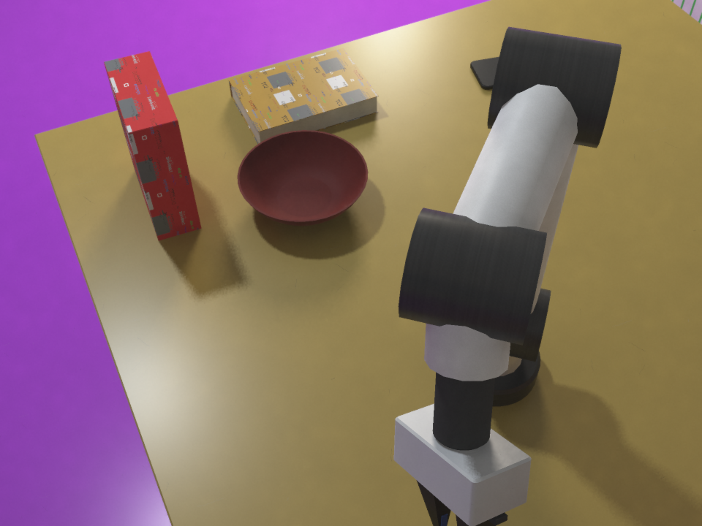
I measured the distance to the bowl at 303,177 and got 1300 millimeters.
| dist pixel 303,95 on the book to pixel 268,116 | 76 millimeters |
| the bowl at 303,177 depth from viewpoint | 1300 millimeters |
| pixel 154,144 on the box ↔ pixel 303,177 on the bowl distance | 275 millimeters |
